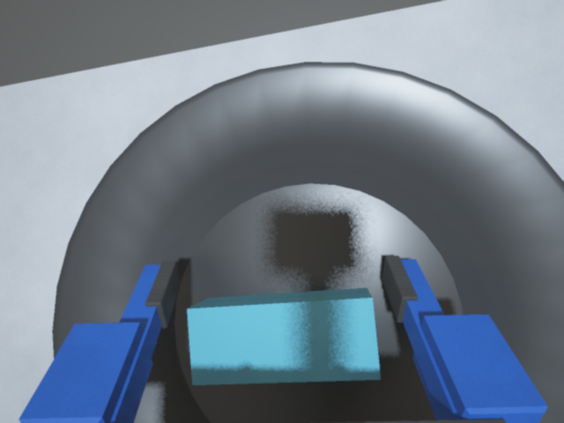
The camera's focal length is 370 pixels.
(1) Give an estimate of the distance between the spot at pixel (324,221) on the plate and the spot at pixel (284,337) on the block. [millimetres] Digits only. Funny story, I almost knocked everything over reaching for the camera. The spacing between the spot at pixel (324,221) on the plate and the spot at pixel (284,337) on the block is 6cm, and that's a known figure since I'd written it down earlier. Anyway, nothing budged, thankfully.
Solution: 60
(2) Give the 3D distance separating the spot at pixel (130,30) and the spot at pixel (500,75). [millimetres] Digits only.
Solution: 202
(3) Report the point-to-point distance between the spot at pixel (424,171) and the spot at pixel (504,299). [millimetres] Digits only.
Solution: 68
